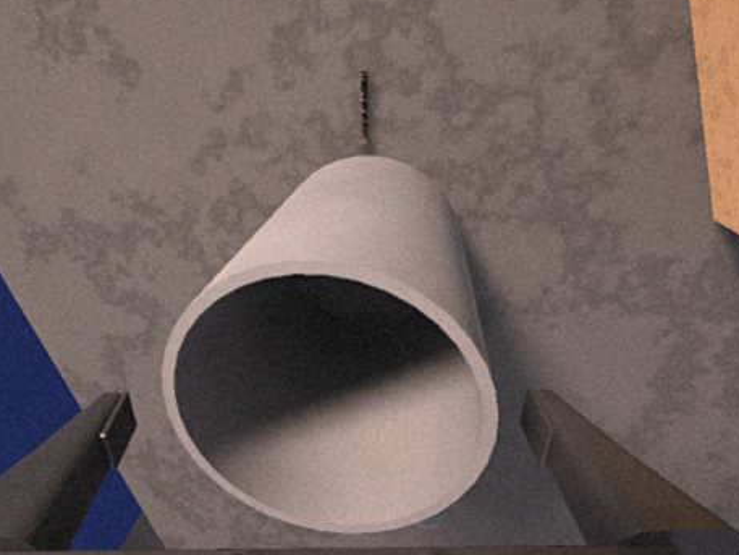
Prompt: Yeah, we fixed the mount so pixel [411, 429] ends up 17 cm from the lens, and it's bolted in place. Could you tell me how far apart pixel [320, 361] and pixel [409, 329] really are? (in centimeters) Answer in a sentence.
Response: I get 4.8 cm.

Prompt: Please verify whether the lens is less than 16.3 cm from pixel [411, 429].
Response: No

